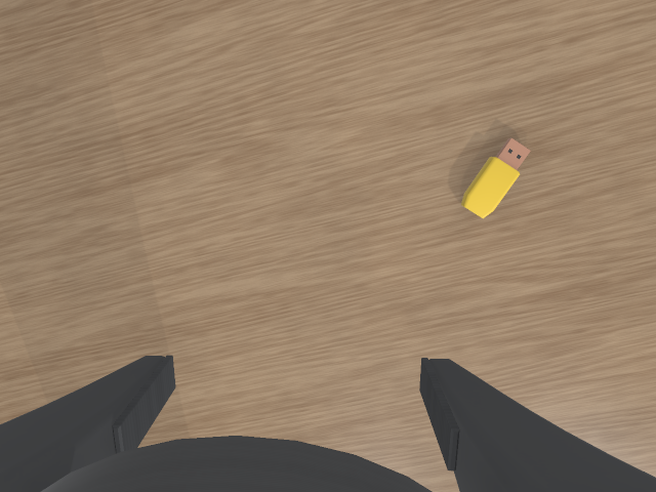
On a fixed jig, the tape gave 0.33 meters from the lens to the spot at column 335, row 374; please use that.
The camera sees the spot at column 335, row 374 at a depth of 0.33 meters.
